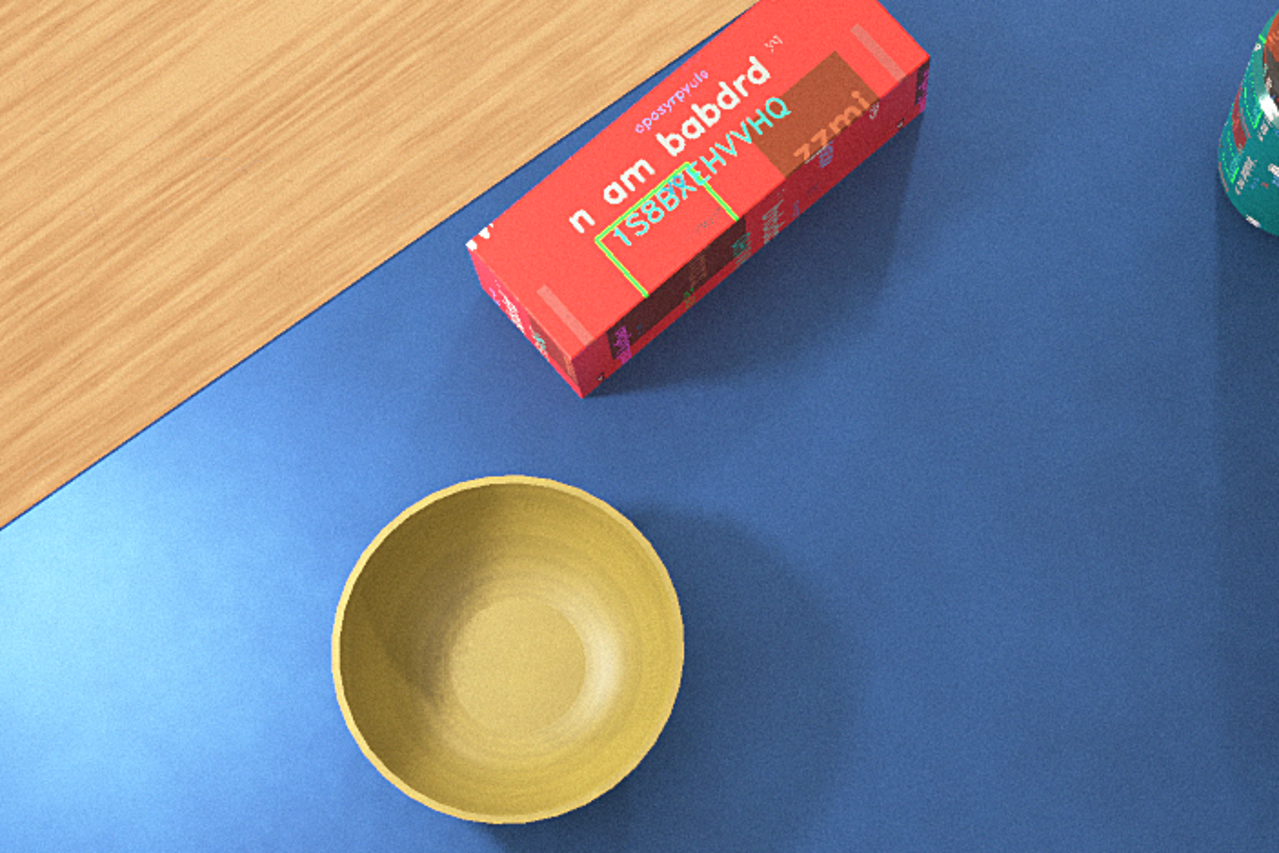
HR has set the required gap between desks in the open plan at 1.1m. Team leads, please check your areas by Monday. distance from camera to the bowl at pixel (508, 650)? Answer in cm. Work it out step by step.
Real size ~ 13.9 cm
Endpoints: (383, 774), (633, 524)
Size in the image = sqrt((633 - 383)**2 + (774 - 524)**2) = 354 px
Focal length ~ 3260 px
Distance from the camera = focal length * real size / size in the image = 3260 * 13.9 / 354 = 128.0 cm
